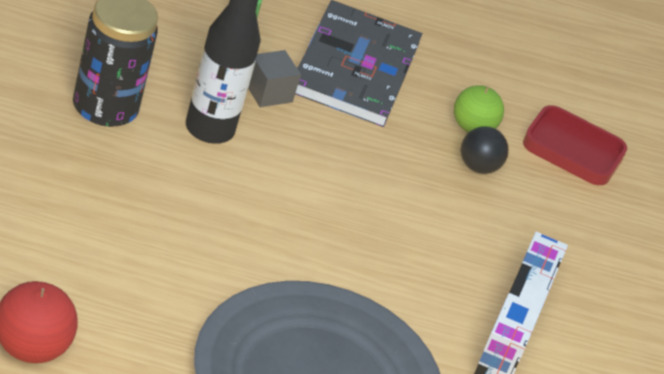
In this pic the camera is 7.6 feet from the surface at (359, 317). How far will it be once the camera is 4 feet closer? That comes to 3.6 feet.
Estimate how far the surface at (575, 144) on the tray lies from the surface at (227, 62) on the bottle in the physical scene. 1.6 feet
